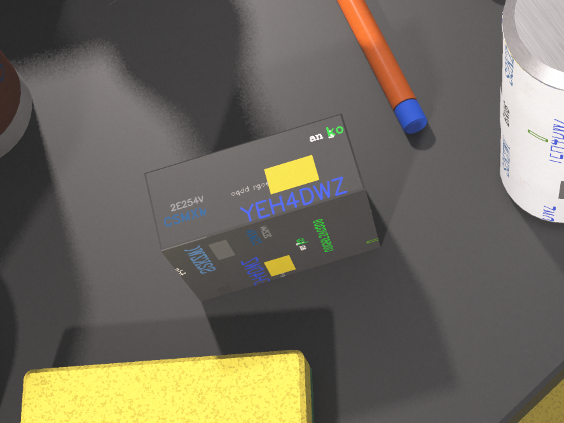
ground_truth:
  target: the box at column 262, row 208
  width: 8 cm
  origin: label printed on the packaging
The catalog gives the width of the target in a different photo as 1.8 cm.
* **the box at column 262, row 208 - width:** 8 cm
